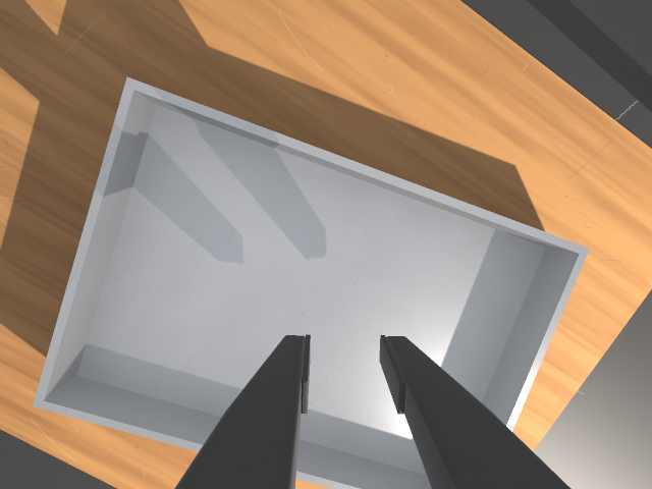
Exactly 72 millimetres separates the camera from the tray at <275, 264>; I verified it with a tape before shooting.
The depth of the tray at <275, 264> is 72 millimetres.
